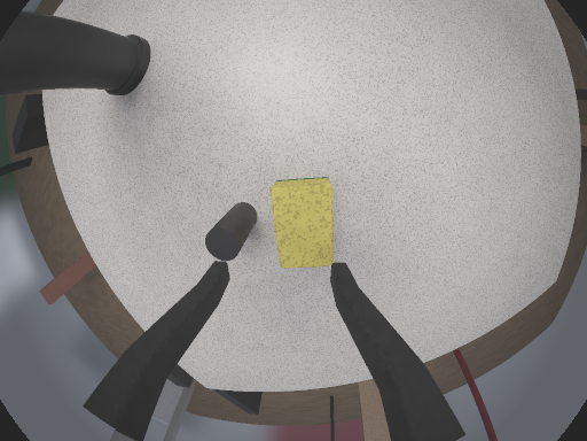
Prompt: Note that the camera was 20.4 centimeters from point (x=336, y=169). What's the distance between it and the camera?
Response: 20.4 centimeters.

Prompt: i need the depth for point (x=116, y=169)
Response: 21.7 centimeters.

